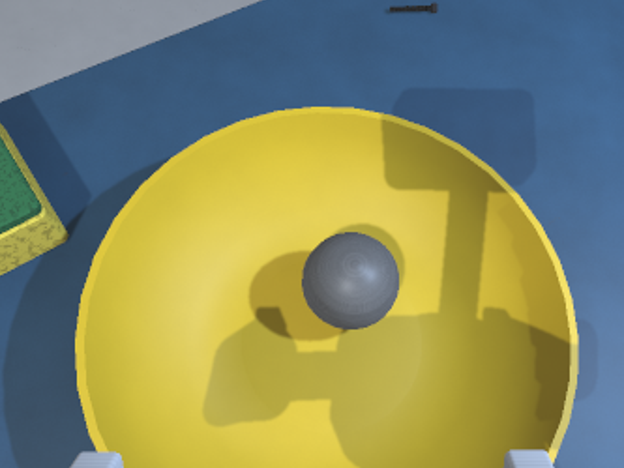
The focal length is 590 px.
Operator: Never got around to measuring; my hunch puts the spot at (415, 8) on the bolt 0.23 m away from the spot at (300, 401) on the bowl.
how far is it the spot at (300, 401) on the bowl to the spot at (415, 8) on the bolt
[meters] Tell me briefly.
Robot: Roughly 0.216 m.
